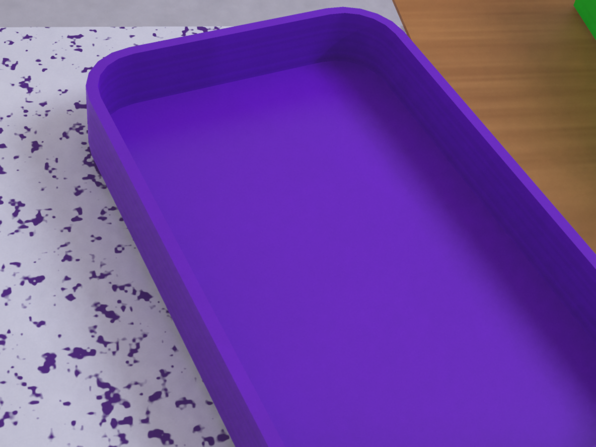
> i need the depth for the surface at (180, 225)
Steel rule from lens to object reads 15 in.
15 in
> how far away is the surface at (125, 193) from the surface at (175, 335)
around 2.3 in
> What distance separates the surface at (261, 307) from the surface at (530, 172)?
around 5.8 in
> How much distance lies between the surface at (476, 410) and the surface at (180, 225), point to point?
around 5.2 in
